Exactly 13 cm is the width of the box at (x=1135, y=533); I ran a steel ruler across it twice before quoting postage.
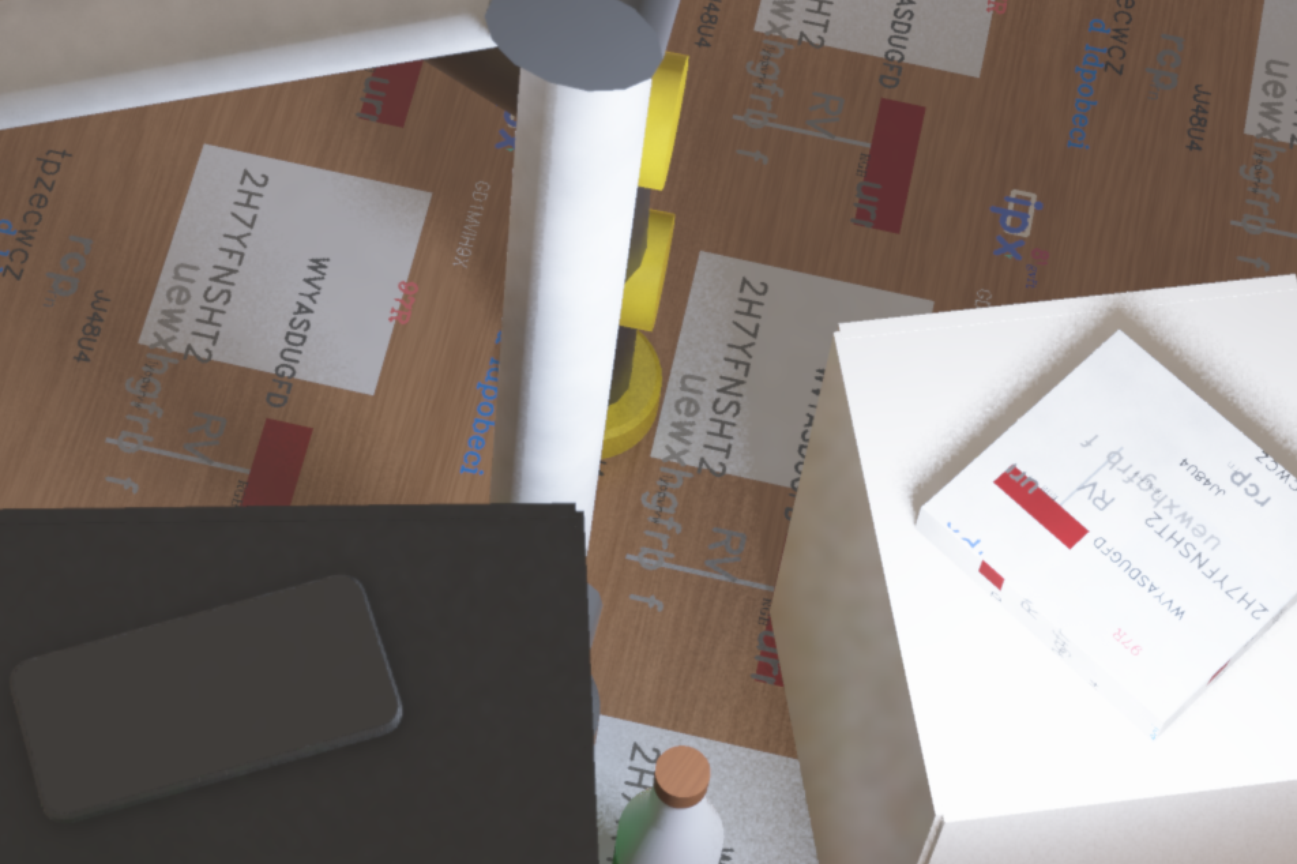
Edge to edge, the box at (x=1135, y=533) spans 13 cm.
